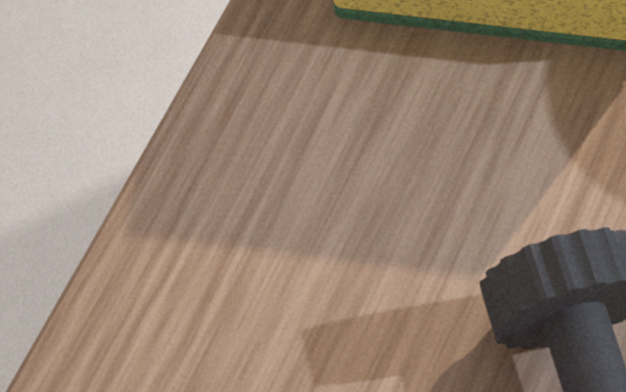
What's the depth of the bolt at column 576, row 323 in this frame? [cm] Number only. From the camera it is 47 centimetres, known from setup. 47
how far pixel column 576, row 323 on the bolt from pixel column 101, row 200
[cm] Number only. 106.3
